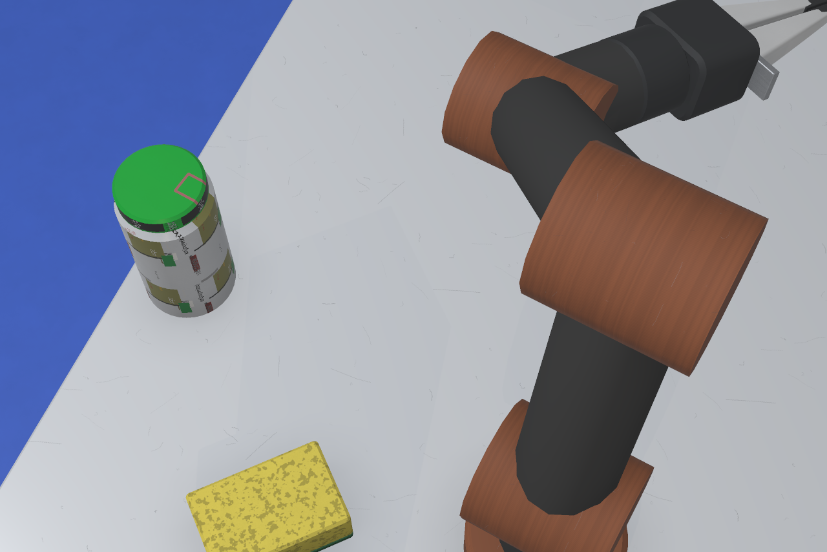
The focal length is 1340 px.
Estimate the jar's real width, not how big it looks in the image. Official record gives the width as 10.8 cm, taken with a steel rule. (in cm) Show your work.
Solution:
Actual size ≈ 10.8 cm, as given
So the width is 10.8 cm.
